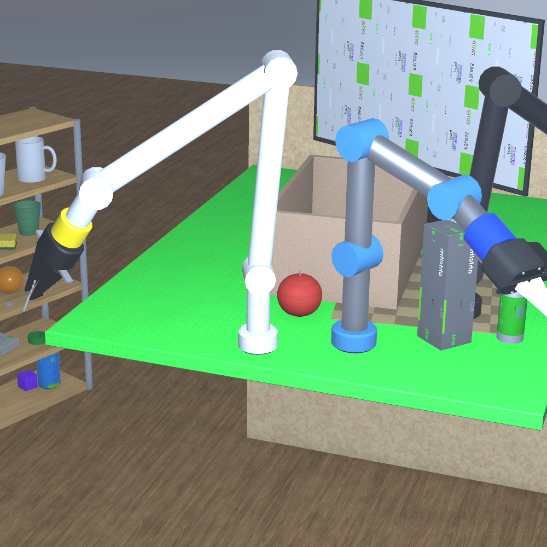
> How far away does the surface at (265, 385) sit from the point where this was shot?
~339cm
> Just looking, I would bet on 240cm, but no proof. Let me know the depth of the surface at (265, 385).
~339cm
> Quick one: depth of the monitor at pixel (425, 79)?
~272cm
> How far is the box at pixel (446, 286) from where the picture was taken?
~212cm
